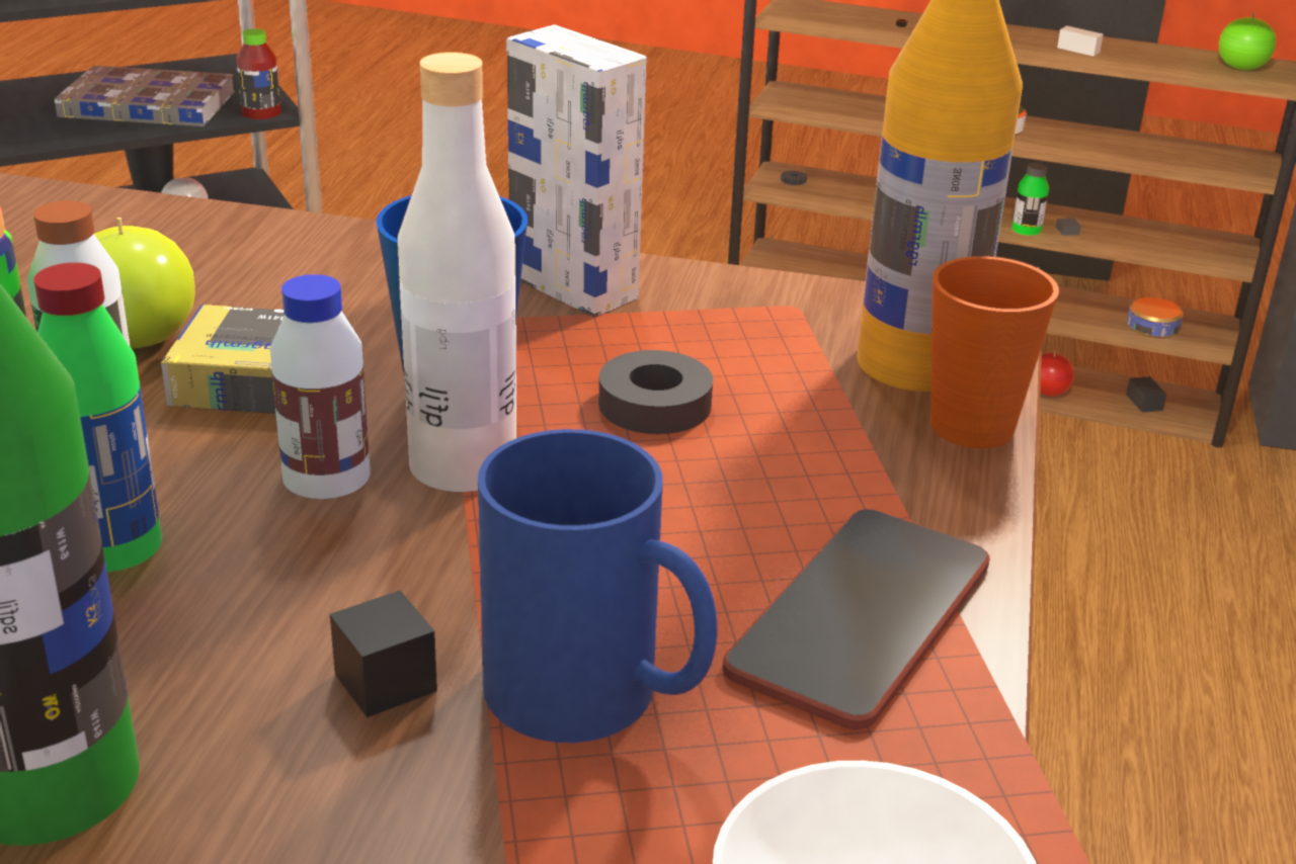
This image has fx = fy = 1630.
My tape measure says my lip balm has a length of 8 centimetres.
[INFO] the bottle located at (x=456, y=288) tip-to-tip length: 24 centimetres
